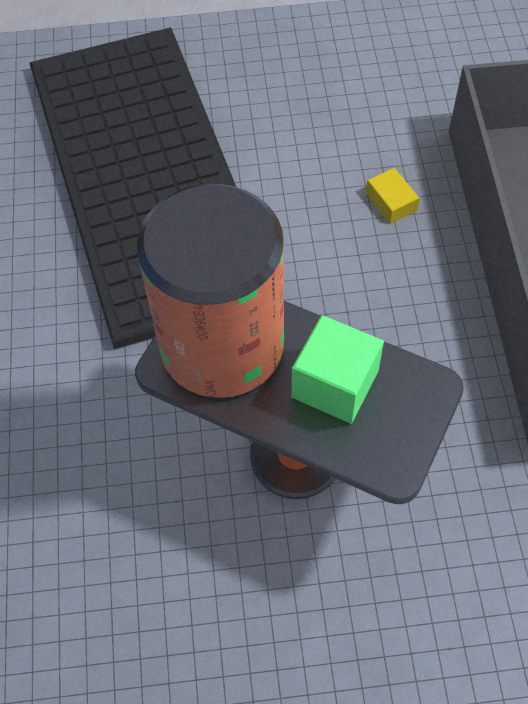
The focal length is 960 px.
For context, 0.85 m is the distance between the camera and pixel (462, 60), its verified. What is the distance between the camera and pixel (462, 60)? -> The camera is 0.85 m from pixel (462, 60).
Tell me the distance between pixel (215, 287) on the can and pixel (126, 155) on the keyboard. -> 0.355 m
